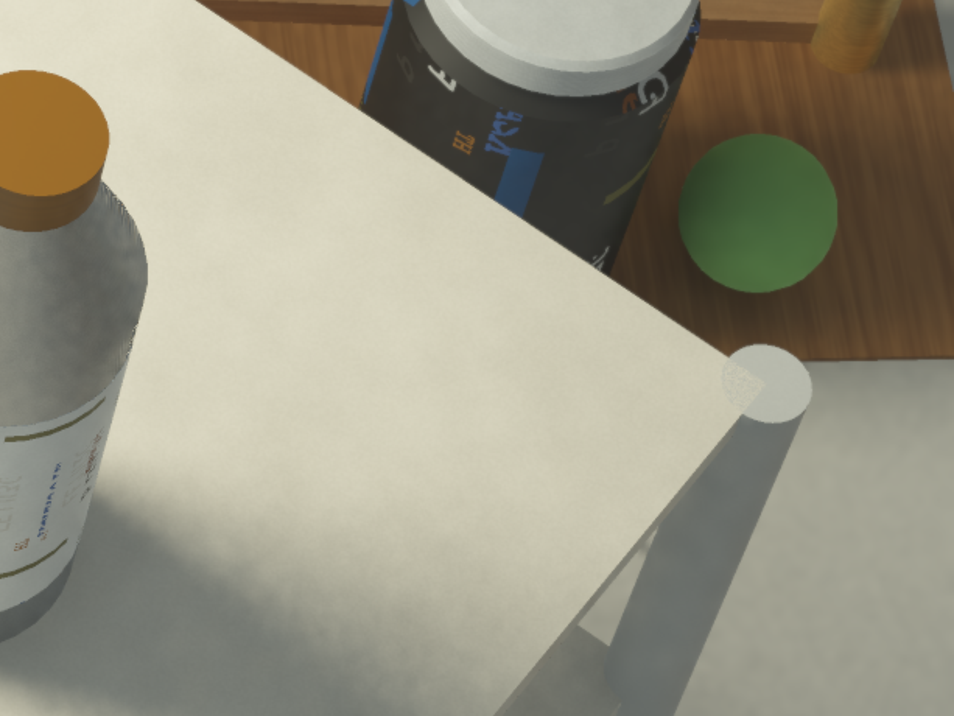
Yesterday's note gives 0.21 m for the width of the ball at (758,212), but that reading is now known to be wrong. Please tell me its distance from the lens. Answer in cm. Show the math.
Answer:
Actual size ≈ 4.2 cm
Opposite edges: (679, 213), (836, 213)
Size in pixels = 836 − 679 = 157 px
Focal length ≈ 6920 px
Distance = focal length × actual size ÷ size in pixels = 6920 × 4.2 ÷ 157 = 185.1 cm
